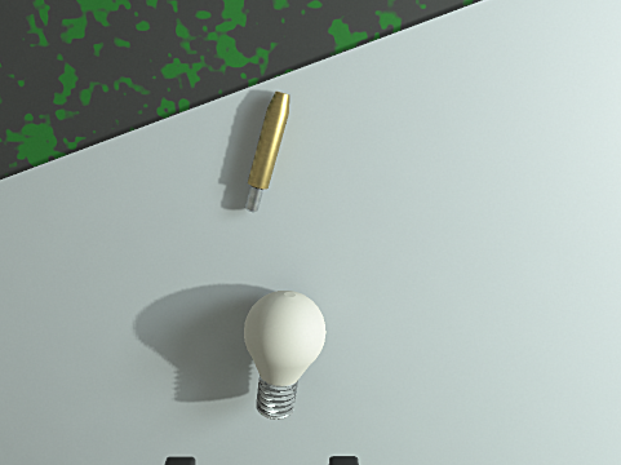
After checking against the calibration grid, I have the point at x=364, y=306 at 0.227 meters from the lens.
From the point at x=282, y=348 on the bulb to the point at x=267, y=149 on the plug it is 0.076 meters.
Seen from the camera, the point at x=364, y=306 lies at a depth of 0.227 meters.
